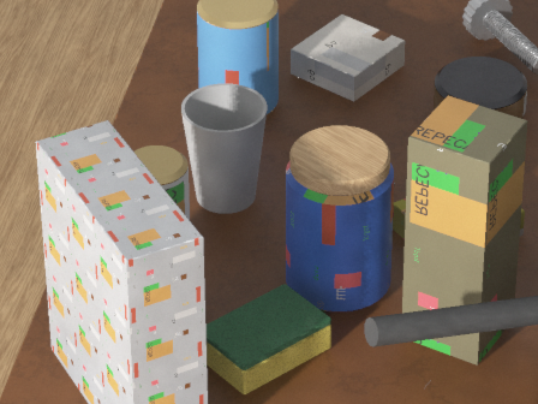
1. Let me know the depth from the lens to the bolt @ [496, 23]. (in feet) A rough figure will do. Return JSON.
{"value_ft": 7}
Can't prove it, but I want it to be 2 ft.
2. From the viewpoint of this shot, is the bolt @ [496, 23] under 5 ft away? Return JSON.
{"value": false}
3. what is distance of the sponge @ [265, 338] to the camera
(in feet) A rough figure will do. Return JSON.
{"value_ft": 6}
